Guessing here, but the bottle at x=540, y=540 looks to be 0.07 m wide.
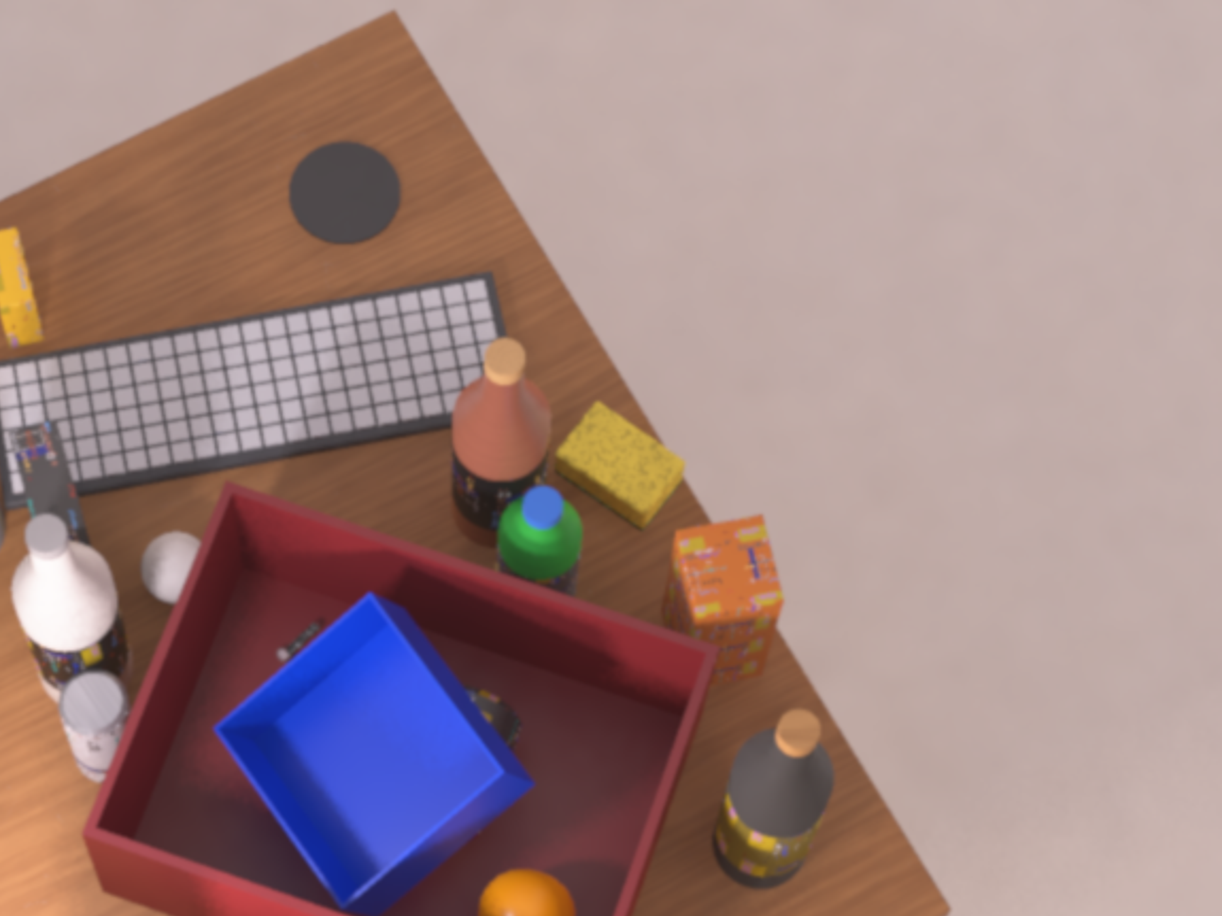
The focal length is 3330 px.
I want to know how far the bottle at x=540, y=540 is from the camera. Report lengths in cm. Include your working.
Actual size ≈ 6.2 cm
Edges: (500, 534), (580, 544)
Size in the image = √((580 − 500)² + (544 − 534)²) = 81 px
Depth = focal length × actual size / size in the image = 3330 × 6.2 / 81 = 254.9 cm
